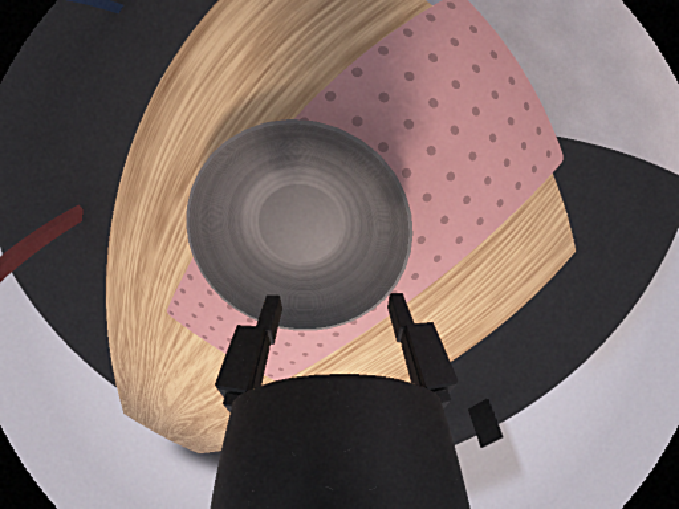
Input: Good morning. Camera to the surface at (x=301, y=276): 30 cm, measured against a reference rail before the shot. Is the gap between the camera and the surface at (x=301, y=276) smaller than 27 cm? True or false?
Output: False.
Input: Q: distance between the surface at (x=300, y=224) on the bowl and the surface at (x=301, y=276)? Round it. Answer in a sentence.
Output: Going straight from the surface at (x=300, y=224) on the bowl to the surface at (x=301, y=276) covers 7 cm.
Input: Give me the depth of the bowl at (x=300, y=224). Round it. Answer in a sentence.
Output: The camera is separated from the bowl at (x=300, y=224) by 27 cm.
